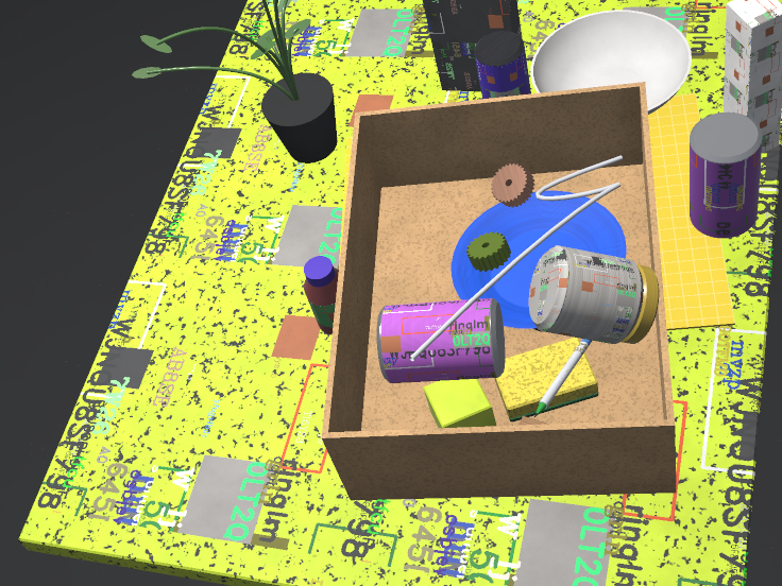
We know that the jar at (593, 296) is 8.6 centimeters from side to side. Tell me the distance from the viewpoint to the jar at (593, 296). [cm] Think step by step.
Physical size = 8.6 cm (your figure)
Edge pixels: (585, 339), (602, 254)
Size in pixels = sqrt((602 - 585)^2 + (339 - 254)^2) = 87 px
Focal length ≈ 1230 px
Depth = focal length * physical size / size in pixels = 1230 * 8.6 / 87 = 121.6 cm
